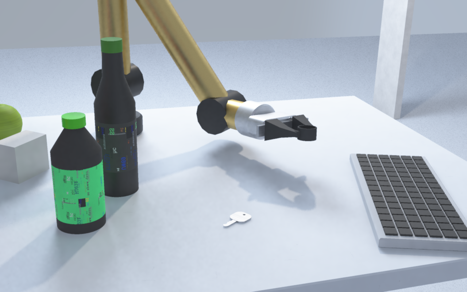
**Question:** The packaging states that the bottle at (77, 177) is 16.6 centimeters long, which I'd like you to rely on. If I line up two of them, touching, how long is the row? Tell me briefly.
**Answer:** That would be 33.2 centimeters.

